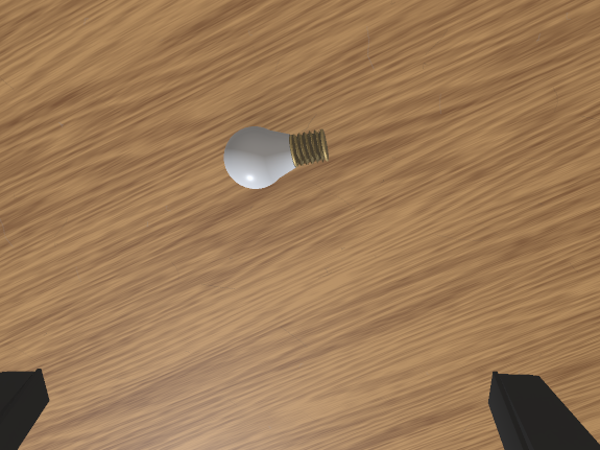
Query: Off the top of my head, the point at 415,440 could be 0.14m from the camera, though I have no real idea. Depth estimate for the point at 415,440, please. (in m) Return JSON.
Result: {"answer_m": 0.31}
